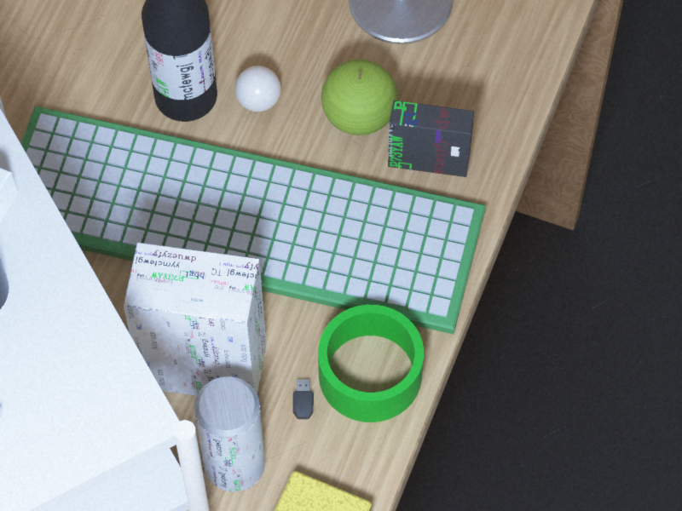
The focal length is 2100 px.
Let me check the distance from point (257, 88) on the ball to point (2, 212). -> around 1.4 feet
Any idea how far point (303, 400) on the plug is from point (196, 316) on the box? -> around 0.6 feet
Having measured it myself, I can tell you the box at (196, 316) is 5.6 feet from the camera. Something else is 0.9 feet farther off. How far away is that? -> 6.5 feet
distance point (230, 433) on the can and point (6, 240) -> around 0.8 feet
